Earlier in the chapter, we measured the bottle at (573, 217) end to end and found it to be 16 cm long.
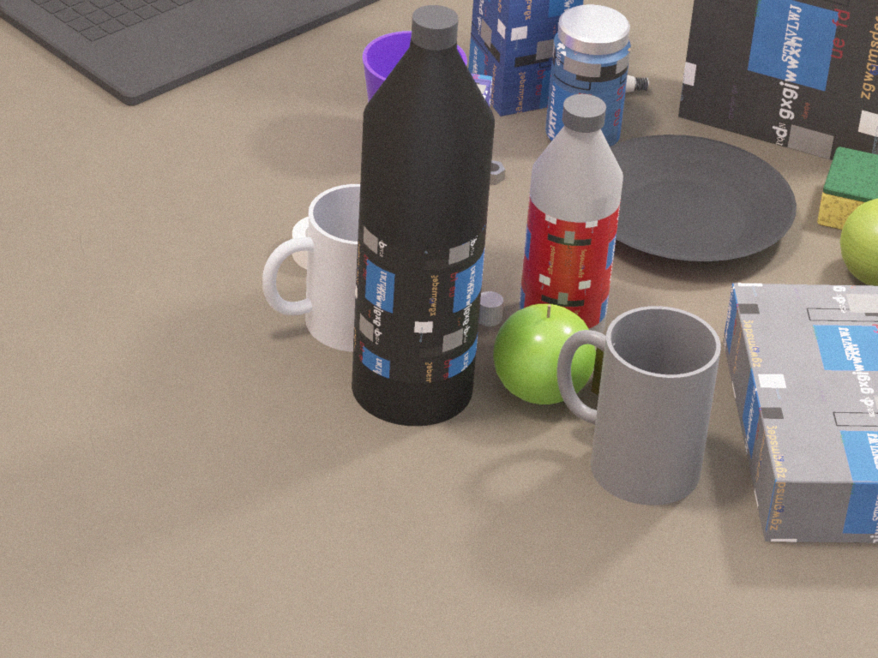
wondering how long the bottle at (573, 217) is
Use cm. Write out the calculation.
Real span = 16.0 cm (your figure)
Answer: 16.0 cm
